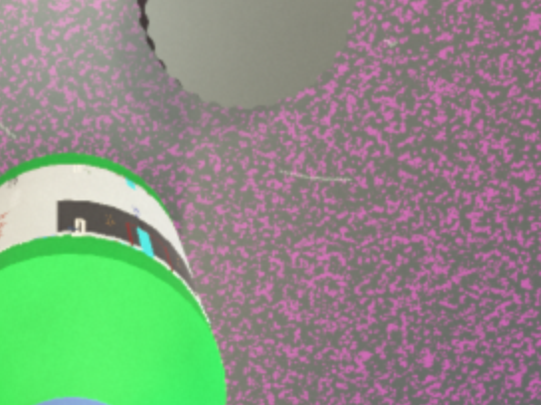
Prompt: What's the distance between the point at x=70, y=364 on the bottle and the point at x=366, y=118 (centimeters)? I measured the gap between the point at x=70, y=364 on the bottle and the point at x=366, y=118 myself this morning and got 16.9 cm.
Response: 16.9 cm

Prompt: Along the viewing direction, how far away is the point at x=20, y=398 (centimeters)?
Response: about 20.7 cm

